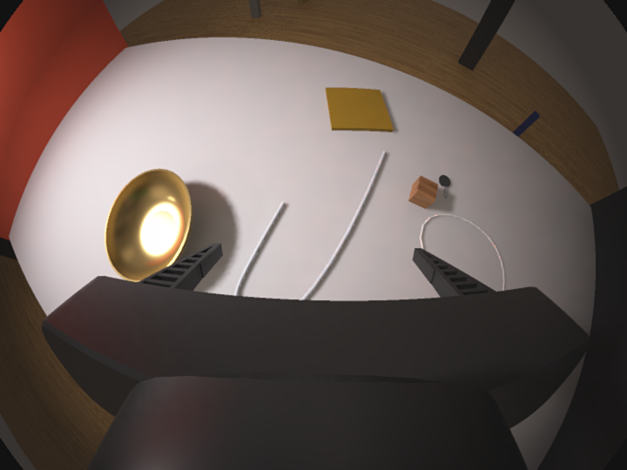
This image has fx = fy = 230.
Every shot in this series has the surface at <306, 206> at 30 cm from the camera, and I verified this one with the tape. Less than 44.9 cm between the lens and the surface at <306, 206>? Yes.
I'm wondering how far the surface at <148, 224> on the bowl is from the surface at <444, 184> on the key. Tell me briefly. 45.2 cm
